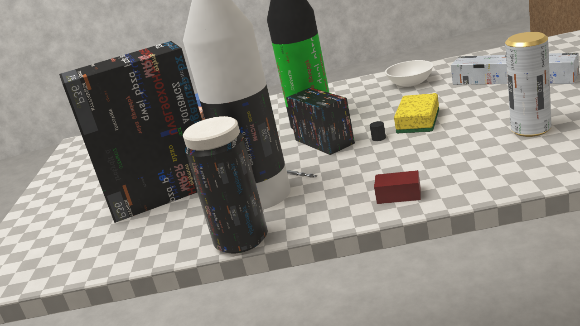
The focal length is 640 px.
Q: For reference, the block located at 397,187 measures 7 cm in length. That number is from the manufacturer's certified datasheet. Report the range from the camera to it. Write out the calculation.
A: Actual size = 7.0 cm, as given
Endpoints: (374, 189), (420, 185)
Size in the image = √((420 - 374)² + (189 - 185)²) = 46 px
Distance = focal length · actual size / size in the image = 640 · 7.0 / 46 = 97.4 cm
